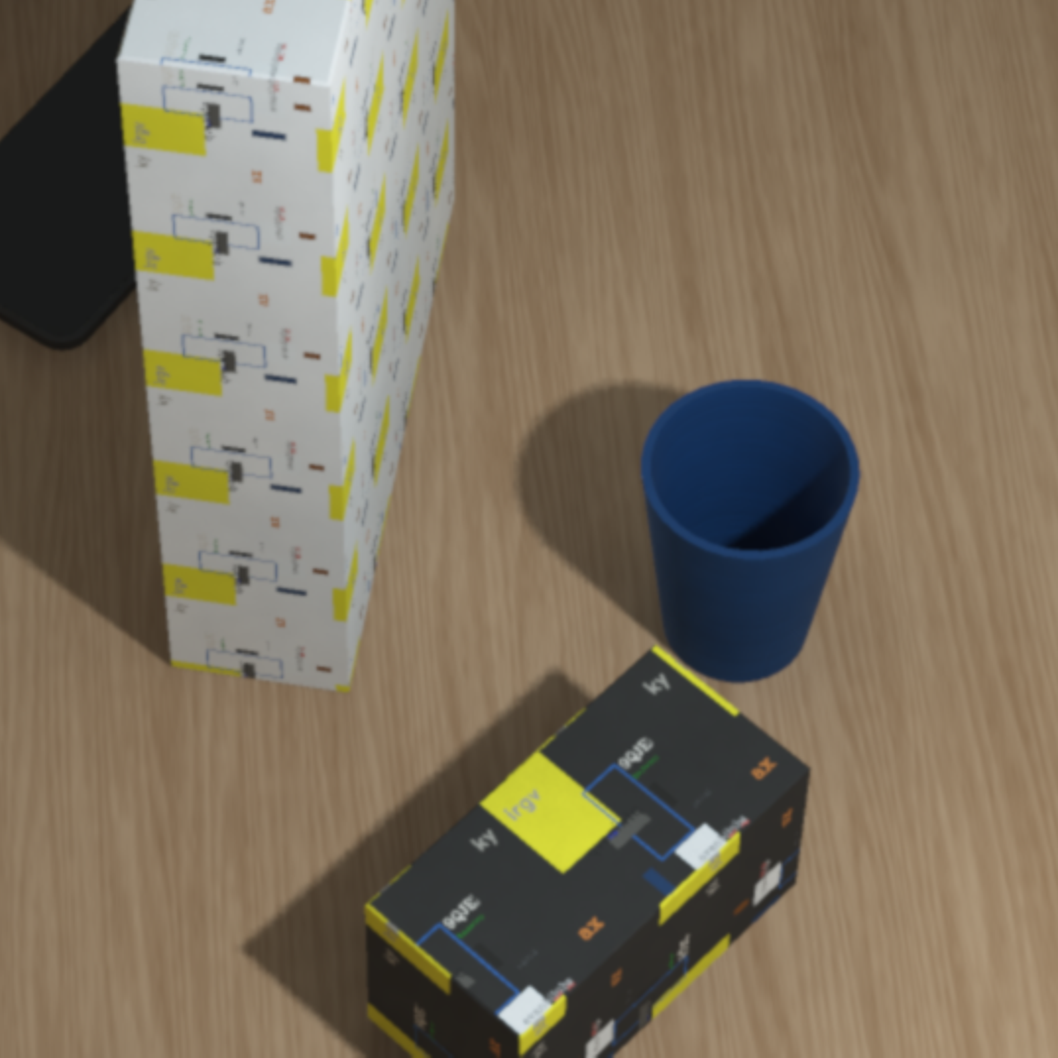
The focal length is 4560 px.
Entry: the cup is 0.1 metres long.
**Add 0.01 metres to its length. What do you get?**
0.11 metres.

